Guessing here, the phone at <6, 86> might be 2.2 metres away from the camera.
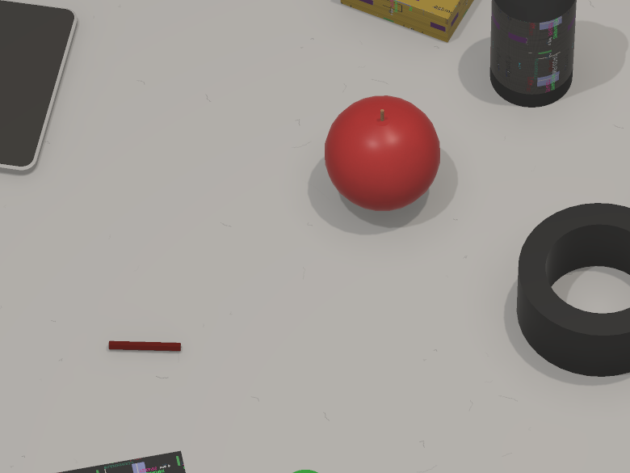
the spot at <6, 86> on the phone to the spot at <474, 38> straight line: 0.3 metres
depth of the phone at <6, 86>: 3 metres
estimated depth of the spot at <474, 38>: 3 metres
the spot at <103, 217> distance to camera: 2.9 metres
